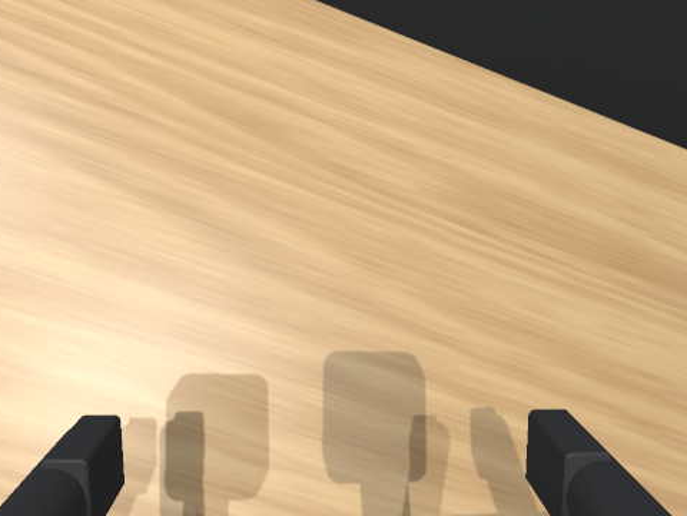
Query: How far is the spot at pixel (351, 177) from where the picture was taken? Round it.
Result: Somewhere near 26 centimeters.
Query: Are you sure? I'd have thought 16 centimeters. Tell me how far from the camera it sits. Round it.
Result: Close to 26 centimeters.
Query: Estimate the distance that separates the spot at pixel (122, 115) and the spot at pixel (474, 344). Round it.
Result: About 17 centimeters apart.
